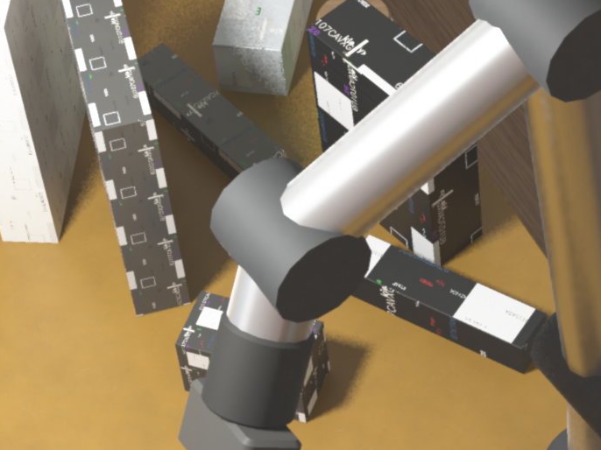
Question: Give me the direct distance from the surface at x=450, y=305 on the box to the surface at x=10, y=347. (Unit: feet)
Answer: It comes to 1.4 feet.

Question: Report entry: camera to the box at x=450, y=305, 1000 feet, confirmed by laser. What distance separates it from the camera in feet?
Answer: About 8.5 feet, going by the photo. Is 1000 feet a typo?

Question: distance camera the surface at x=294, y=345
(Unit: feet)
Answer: The camera is 7 feet from the surface at x=294, y=345.

